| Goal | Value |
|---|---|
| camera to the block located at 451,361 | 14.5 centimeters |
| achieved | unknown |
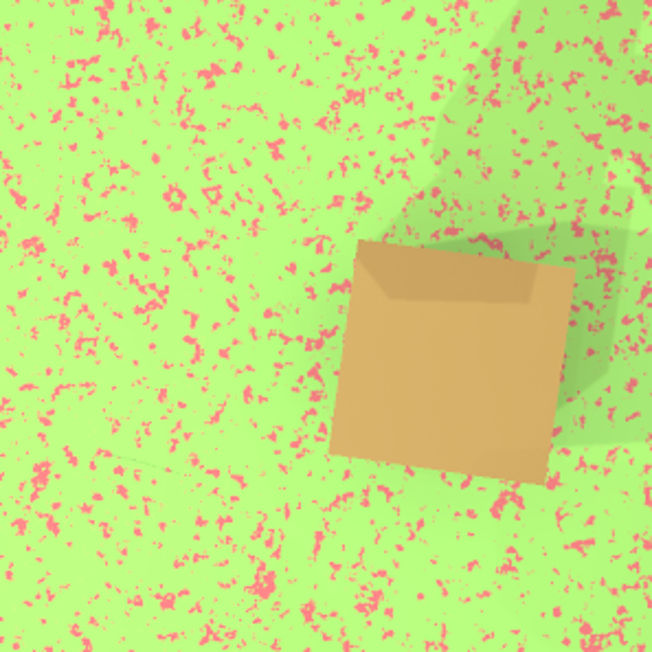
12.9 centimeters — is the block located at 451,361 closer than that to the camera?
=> No.
